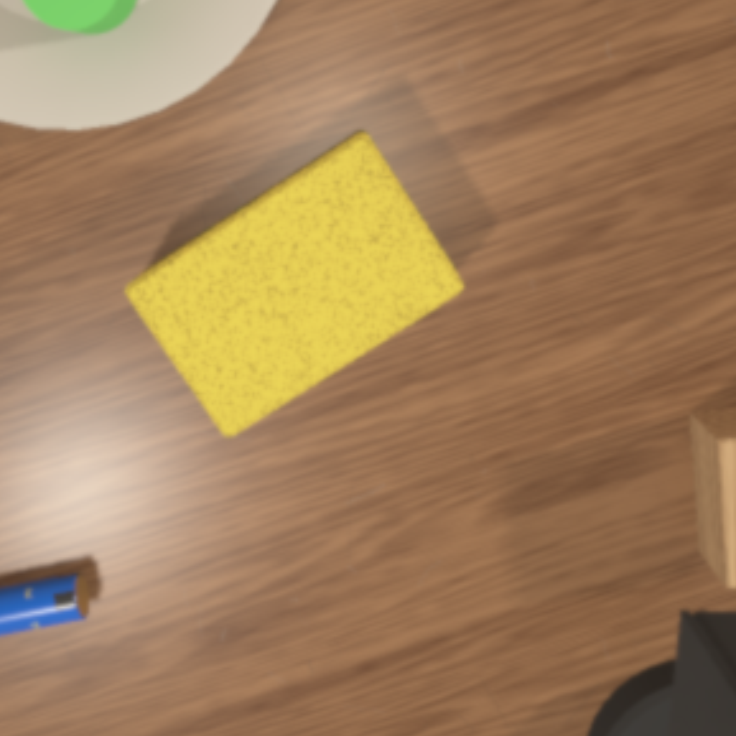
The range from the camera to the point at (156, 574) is 44.9 cm.
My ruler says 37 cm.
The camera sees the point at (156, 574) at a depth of 37 cm.
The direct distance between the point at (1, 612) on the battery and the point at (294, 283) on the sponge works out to 14.6 cm.
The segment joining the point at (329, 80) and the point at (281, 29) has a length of 2.1 cm.
